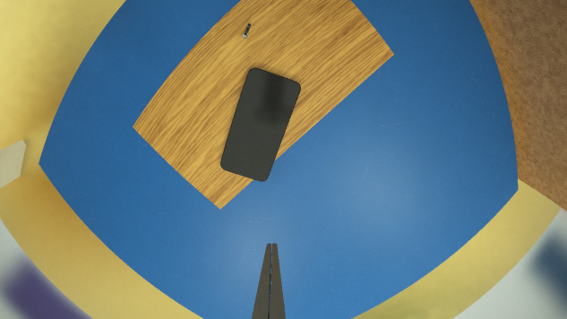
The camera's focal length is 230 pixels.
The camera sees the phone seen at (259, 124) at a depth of 32.1 cm.
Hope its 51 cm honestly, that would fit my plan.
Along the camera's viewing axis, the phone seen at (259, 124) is 32.1 cm out.
